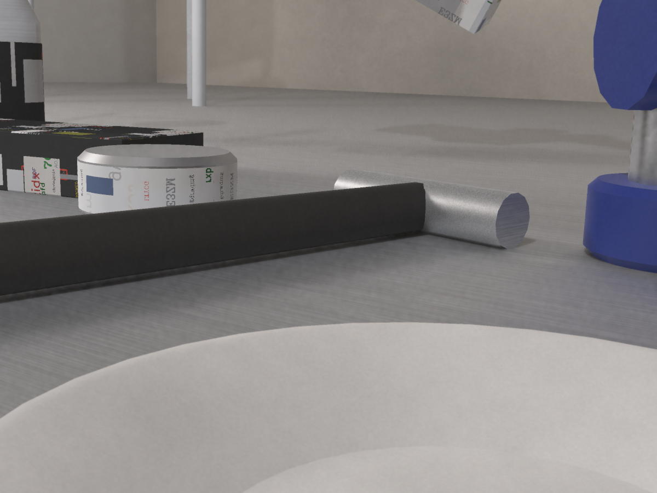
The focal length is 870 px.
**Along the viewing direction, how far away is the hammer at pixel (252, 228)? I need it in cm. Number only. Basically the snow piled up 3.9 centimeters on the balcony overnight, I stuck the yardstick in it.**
36

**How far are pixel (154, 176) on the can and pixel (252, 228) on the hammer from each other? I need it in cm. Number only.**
9.6

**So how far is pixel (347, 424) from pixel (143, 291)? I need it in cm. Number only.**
15.1

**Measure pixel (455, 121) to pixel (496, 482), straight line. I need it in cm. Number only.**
133

